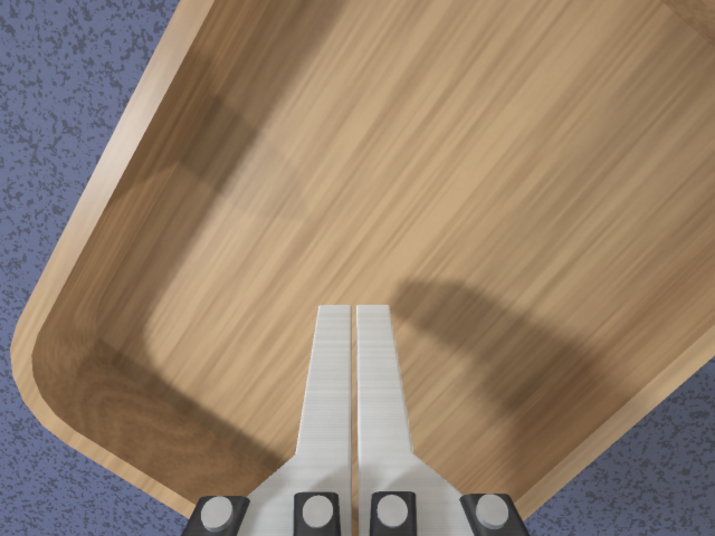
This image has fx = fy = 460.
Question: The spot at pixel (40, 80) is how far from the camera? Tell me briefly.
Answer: Depth: 0.125 metres.

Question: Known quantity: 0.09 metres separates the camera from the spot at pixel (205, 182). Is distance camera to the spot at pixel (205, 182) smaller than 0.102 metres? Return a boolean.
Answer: True

